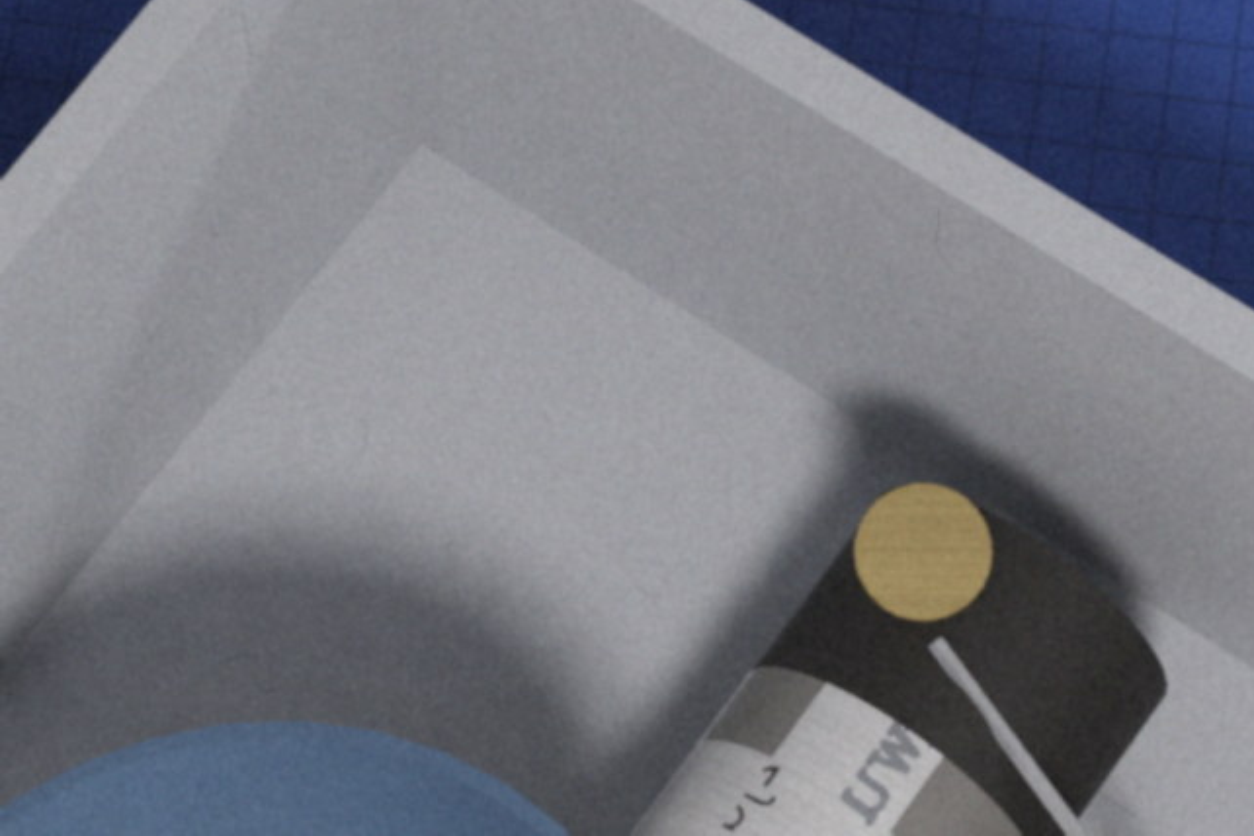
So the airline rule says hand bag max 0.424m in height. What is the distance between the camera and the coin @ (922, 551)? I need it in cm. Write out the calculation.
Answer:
True size ≈ 2.3 cm
Edge pixels: (854, 551), (991, 551)
Apparent size = 991 - 854 = 137 px
Focal length ≈ 5270 px
Distance from the camera = focal length * true size / apparent size = 5270 * 2.3 / 137 = 88.5 cm
